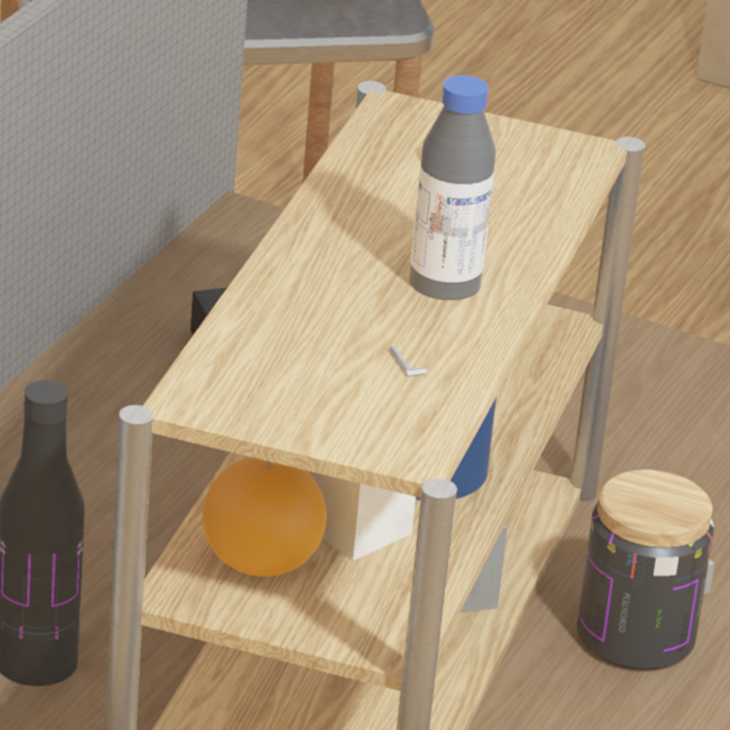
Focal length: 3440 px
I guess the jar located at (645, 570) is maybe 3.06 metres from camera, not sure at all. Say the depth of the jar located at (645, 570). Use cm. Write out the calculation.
True size ≈ 8.7 cm
Opposite edges: (586, 560), (704, 579)
Size in the image = sqrt((704 - 586)^2 + (579 - 560)^2) = 120 px
Distance = focal length * true size / size in the image = 3440 * 8.7 / 120 = 249.4 cm
